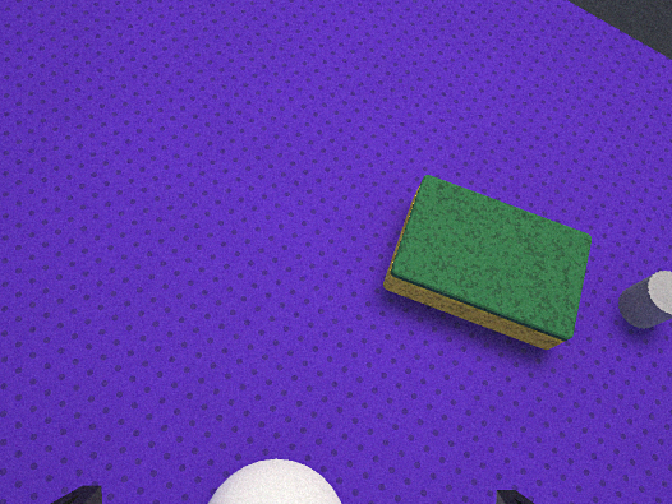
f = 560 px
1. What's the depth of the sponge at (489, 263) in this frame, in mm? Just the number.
320
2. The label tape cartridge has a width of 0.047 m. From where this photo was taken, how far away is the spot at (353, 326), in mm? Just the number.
326
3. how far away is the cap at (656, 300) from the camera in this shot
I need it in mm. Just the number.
321
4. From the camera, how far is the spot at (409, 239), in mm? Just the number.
320
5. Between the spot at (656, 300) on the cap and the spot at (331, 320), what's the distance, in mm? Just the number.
186
